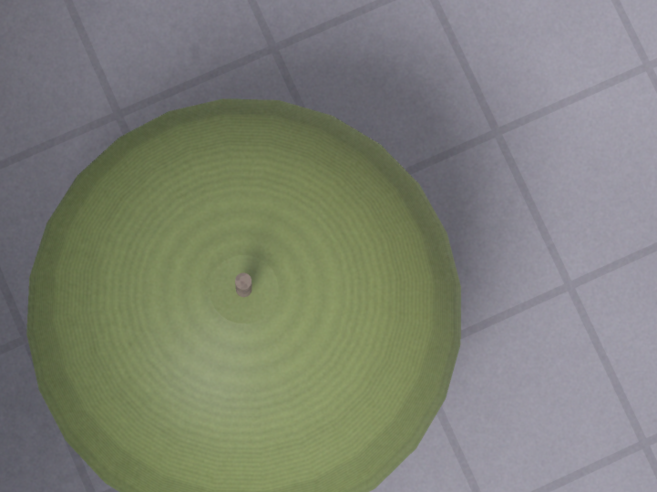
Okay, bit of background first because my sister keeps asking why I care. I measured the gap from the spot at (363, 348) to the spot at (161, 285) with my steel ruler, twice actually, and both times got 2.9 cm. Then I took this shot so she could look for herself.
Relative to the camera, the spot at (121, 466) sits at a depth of 26.1 cm.
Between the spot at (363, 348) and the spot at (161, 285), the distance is 2.9 cm.
